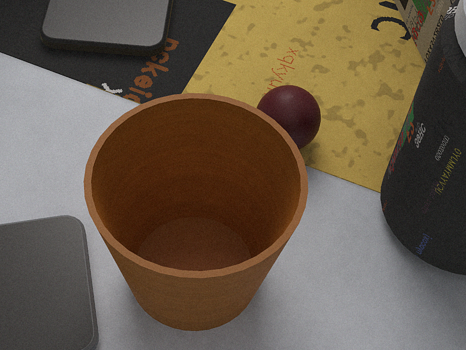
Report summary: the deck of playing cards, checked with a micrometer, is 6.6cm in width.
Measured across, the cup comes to 8.9cm.
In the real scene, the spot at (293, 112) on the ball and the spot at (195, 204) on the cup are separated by 6.8cm, point to point.
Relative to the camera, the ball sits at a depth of 39.2cm.
